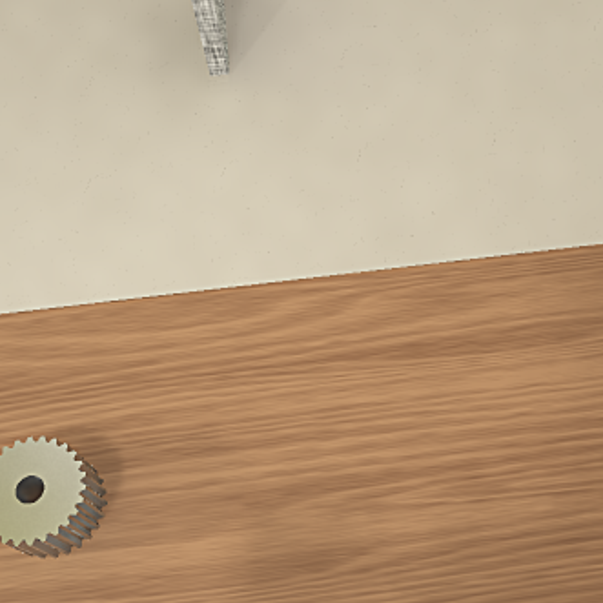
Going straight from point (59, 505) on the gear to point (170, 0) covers 1569 millimetres.
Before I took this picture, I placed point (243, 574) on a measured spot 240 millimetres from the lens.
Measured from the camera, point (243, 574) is 240 millimetres away.
